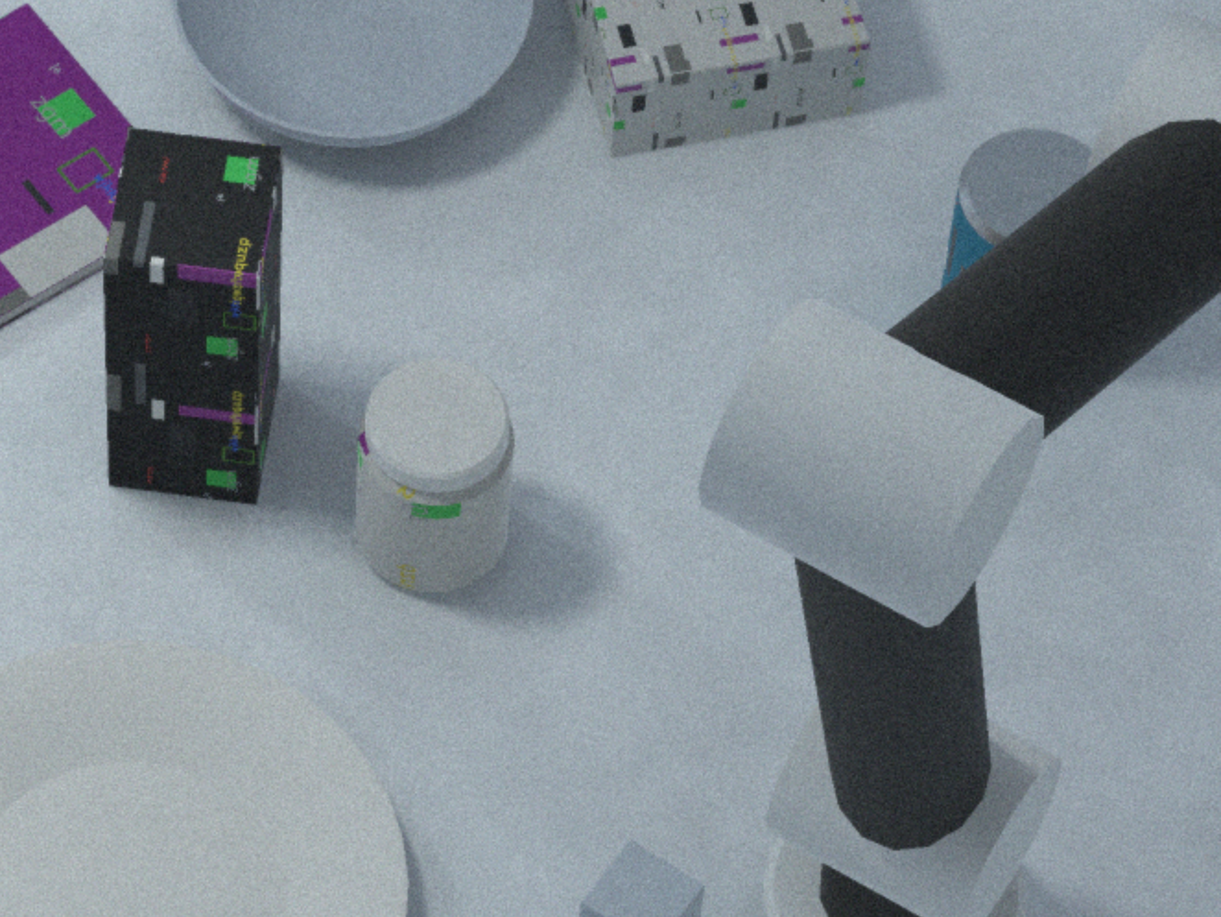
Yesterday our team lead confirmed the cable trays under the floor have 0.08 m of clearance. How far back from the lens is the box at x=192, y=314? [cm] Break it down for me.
Real size ≈ 8.1 cm
Endpoints: (106, 314), (280, 317)
Size in the image = √((280 − 106)² + (317 − 314)²) = 174 px
Focal length ≈ 6400 px
Distance = focal length × real size / size in the image = 6400 × 8.1 / 174 = 297.9 cm
